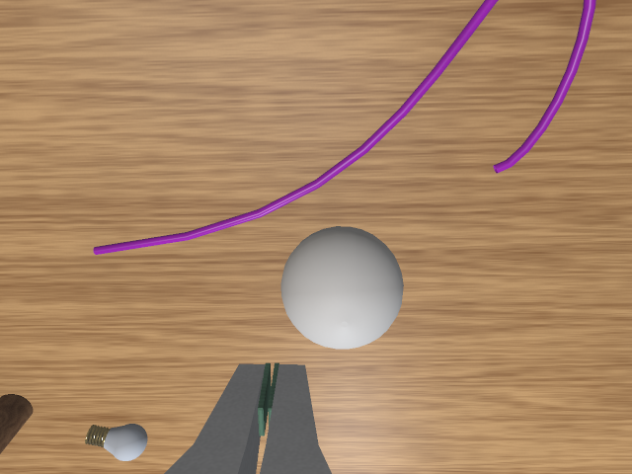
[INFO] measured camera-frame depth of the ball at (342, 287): 16.3 centimetres
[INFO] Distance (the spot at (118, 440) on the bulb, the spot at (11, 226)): 14.5 centimetres
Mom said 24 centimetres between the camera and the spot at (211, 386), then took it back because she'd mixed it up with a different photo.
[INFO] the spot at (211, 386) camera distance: 25.8 centimetres
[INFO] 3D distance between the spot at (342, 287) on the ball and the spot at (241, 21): 11.8 centimetres
